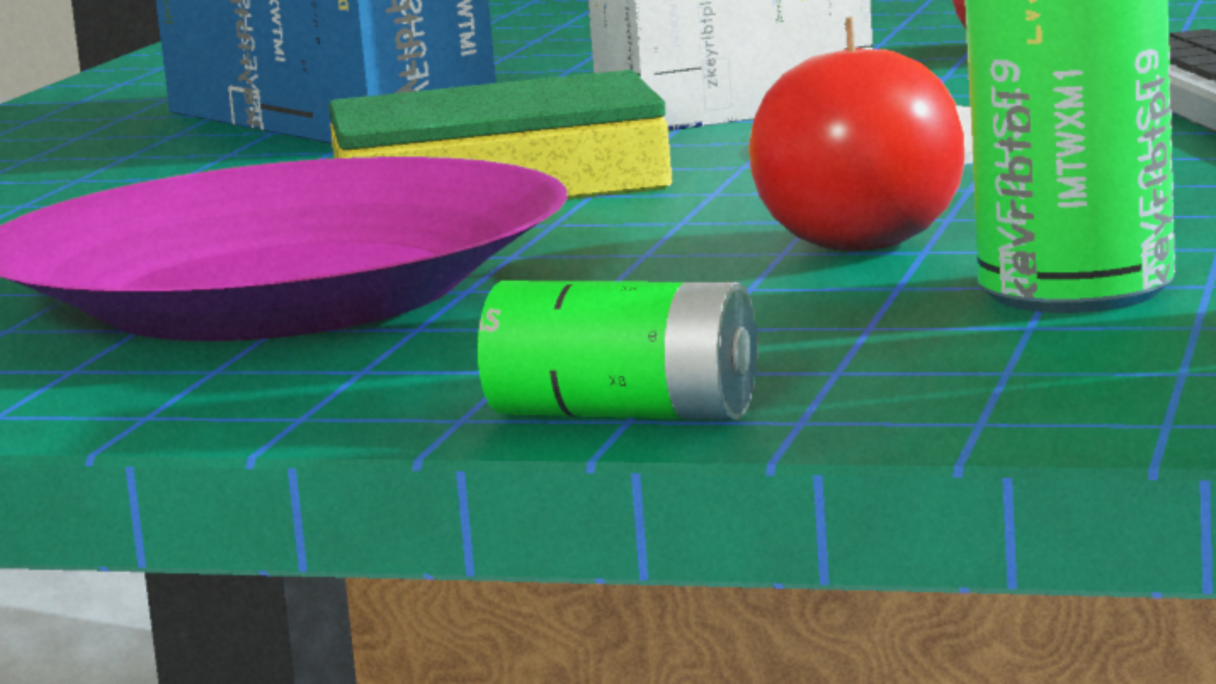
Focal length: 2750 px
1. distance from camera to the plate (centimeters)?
87.3 cm
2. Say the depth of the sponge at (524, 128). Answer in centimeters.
91.6 cm
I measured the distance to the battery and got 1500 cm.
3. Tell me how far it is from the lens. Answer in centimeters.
I think there's been a mix-up: it looks like 65.1 cm, not 1500 cm.
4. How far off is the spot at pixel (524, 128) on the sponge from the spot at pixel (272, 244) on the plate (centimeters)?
9.8 cm
